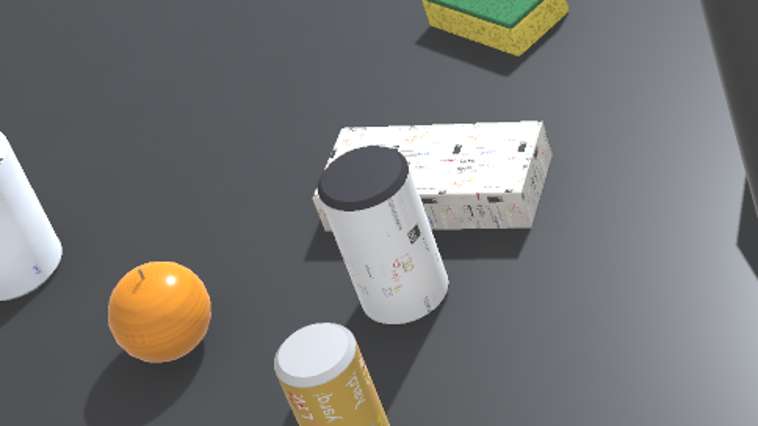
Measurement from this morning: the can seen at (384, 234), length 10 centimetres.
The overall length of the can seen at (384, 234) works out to 10 centimetres.
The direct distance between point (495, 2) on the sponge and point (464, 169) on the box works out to 16 centimetres.
